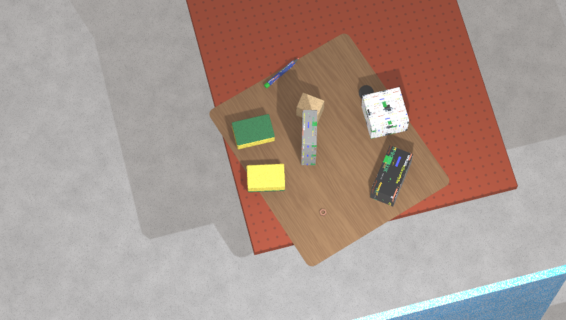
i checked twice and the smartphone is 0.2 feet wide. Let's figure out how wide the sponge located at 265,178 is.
0.2 feet
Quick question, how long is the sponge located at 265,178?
0.3 feet
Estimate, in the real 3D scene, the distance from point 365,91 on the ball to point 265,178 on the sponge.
1.2 feet
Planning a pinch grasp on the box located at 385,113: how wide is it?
0.4 feet
